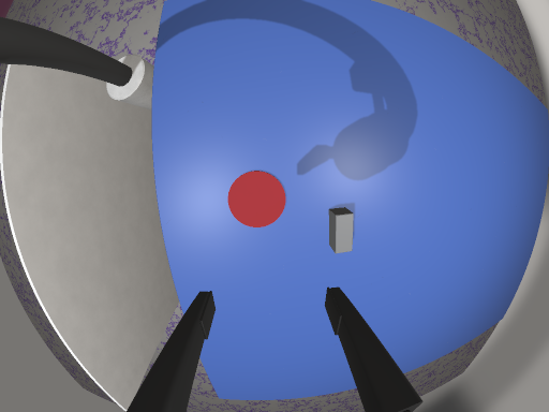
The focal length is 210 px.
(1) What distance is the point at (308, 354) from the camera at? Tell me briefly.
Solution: Its depth is about 18 inches.
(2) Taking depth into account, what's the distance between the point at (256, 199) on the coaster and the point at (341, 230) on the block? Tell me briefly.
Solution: Just about 5.7 inches.
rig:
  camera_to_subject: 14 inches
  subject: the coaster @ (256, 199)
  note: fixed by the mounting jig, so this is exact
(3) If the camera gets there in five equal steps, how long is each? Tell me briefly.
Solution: That would be 2.8 inches.
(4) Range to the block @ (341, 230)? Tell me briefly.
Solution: 13.3 inches.
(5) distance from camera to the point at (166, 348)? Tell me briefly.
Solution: 2.9 inches.
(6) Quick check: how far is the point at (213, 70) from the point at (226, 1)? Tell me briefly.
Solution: 6.2 inches
